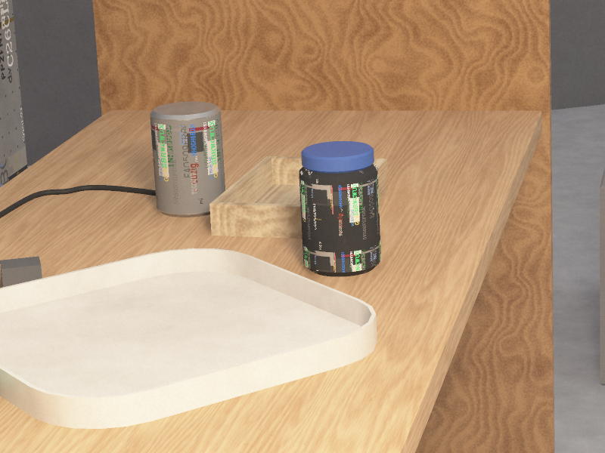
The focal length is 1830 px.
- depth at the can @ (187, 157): 1.9 m
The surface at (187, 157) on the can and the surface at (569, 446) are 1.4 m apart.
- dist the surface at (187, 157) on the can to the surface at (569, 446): 1.4 m
